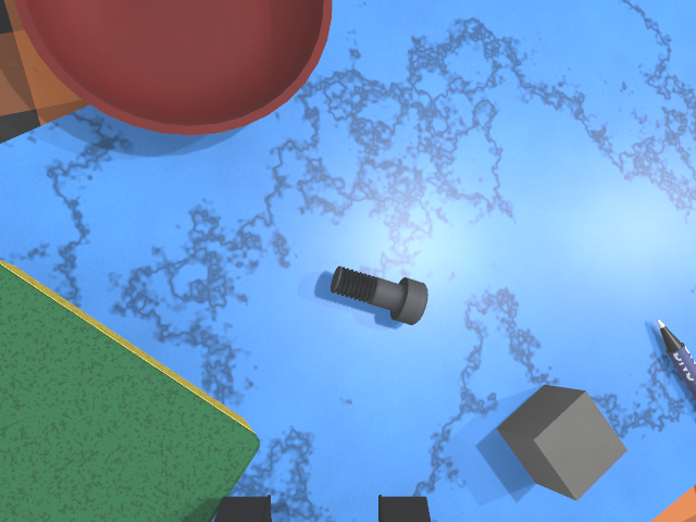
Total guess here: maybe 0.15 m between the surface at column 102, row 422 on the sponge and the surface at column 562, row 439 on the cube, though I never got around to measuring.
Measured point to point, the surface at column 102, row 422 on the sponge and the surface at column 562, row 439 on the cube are 0.14 m apart.
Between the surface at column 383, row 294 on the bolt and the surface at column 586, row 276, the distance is 0.09 m.
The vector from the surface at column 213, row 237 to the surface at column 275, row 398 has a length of 0.06 m.
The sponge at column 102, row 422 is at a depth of 0.17 m.
